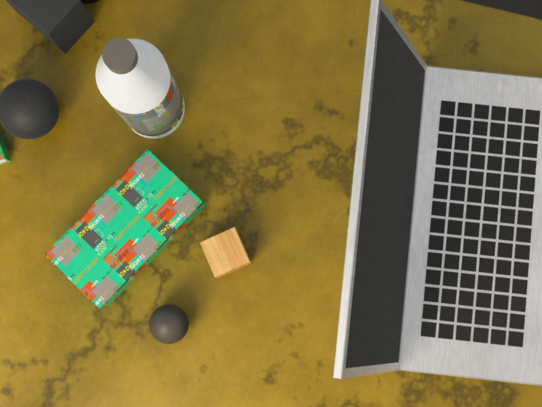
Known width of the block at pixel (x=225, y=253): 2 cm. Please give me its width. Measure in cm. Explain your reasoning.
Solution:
True size = 2.0 cm (your figure)
No estimate is needed, so the answer is 2.0 cm.
